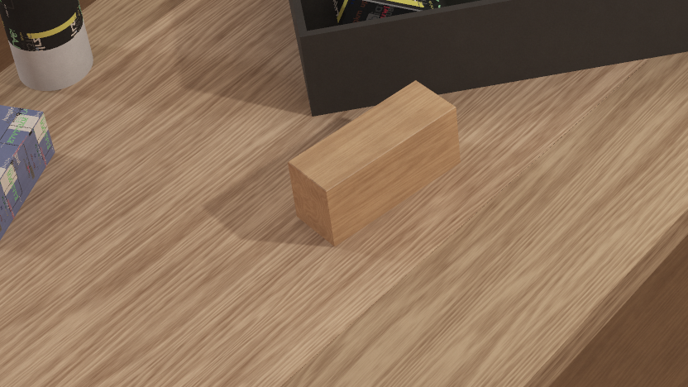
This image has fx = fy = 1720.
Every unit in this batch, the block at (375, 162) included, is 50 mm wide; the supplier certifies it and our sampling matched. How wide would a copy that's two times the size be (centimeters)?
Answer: 10
